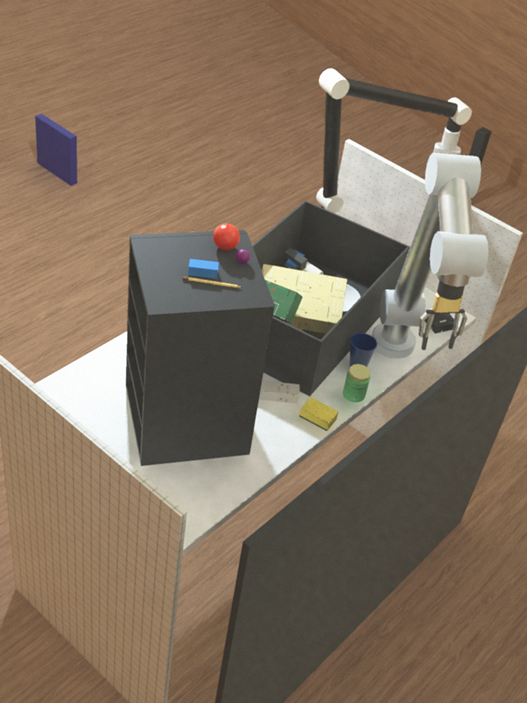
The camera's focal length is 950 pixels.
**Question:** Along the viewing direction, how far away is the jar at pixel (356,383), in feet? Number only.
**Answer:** 9.1

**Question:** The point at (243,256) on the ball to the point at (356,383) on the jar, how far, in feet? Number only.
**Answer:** 2

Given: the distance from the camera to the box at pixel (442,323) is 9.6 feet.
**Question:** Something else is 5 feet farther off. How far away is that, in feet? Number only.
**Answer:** 14.6

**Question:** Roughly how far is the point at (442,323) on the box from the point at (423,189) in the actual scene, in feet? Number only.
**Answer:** 1.5

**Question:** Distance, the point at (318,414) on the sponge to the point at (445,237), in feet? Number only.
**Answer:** 2

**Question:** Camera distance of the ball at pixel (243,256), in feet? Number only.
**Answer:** 7.3

